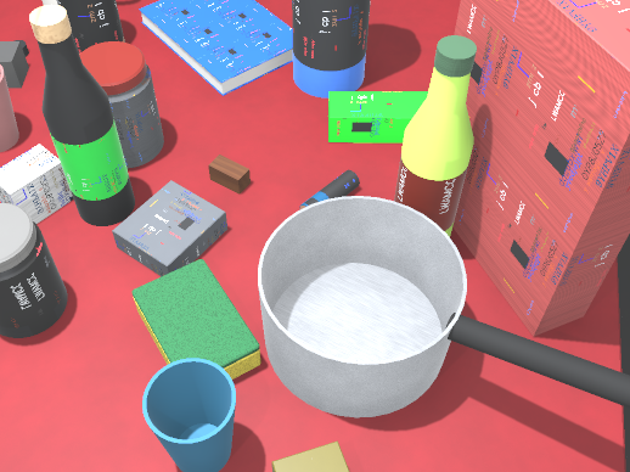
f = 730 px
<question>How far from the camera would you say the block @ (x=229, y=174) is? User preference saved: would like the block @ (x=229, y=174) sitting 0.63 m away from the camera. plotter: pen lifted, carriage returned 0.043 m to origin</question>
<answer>Approximately 0.77 m</answer>
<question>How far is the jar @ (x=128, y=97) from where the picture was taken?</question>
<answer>Approximately 0.73 m</answer>
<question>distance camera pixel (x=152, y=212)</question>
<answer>Approximately 0.72 m</answer>
